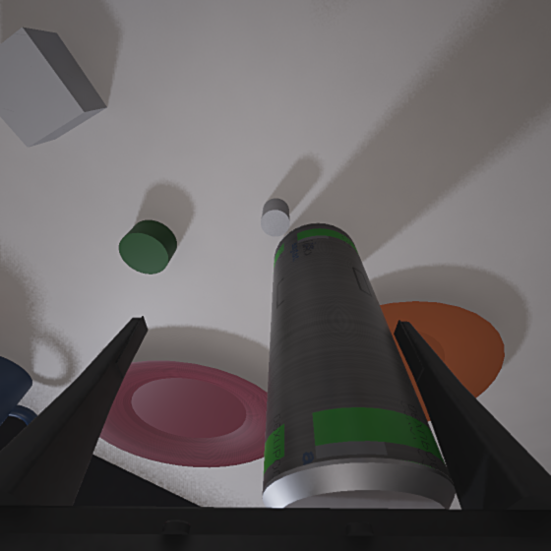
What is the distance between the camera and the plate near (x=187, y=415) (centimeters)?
The plate near (x=187, y=415) is at a depth of 30.1 centimetres.

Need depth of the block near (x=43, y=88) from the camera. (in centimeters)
The block near (x=43, y=88) sits 11.6 centimetres from the camera.

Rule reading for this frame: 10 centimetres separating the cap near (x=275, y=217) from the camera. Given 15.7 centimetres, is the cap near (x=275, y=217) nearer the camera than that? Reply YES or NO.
YES

